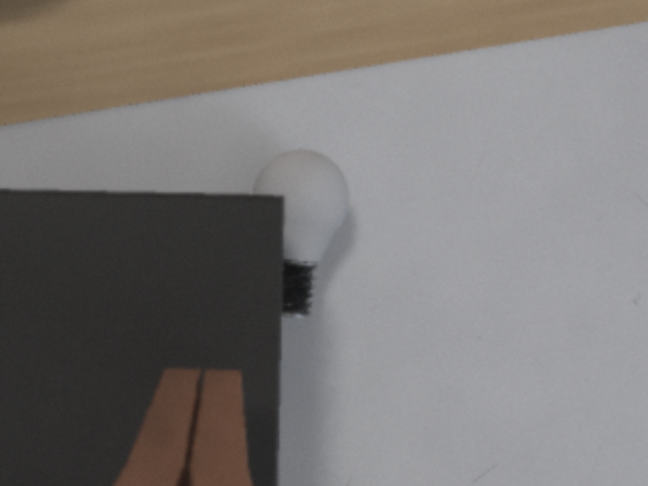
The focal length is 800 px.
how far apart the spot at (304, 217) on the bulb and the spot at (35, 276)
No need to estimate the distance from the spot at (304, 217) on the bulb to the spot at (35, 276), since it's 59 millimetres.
59 millimetres.

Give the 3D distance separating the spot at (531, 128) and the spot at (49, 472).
About 130 millimetres.

